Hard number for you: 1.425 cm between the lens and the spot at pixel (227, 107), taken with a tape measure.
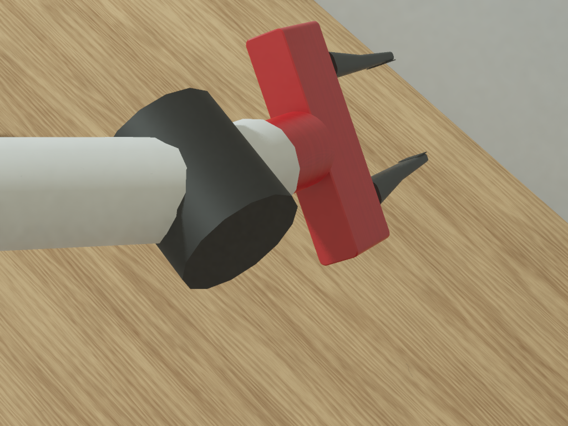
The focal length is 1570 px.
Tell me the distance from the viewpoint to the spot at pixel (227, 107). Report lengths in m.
1.425 cm can't be right. It looks like about 1.425 m.
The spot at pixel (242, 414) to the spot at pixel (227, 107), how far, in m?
Approximately 0.296 m.
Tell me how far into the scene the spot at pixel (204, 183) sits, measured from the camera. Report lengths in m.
The spot at pixel (204, 183) sits about 0.794 m away.
